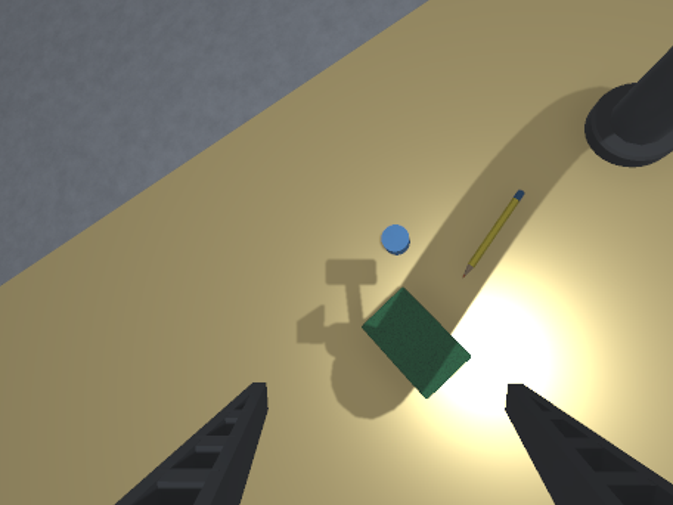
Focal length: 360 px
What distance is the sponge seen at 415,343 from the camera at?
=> 36.9cm
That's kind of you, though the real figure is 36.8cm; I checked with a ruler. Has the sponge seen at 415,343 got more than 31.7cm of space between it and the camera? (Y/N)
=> Y
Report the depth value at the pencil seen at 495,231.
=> 39.1cm
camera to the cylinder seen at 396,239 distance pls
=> 39.9cm
